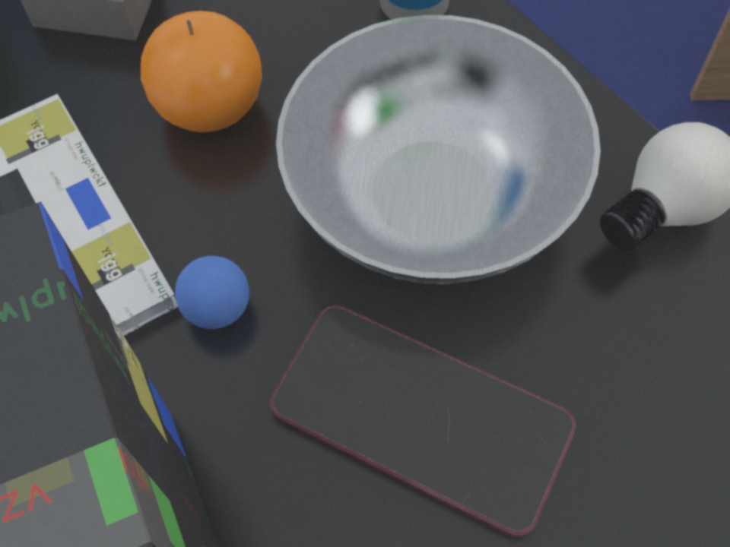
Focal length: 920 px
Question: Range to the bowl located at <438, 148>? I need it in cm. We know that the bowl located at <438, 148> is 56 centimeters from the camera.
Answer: 56 centimeters

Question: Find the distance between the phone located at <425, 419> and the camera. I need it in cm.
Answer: Approx. 47.5 centimeters

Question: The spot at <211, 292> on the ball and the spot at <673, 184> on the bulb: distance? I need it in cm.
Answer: Approx. 25.4 centimeters

